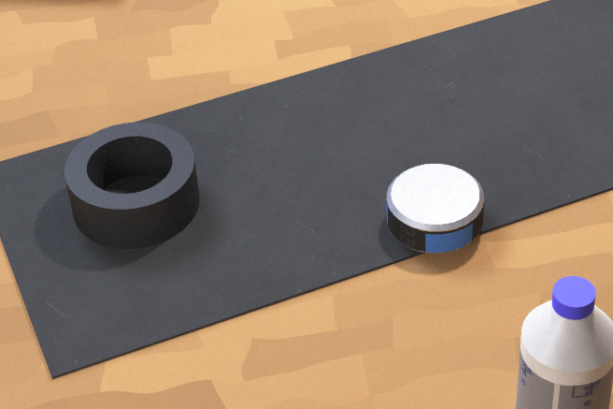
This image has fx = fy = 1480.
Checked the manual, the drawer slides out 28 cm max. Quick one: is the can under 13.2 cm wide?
yes
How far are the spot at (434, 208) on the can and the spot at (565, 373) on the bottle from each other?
26 cm
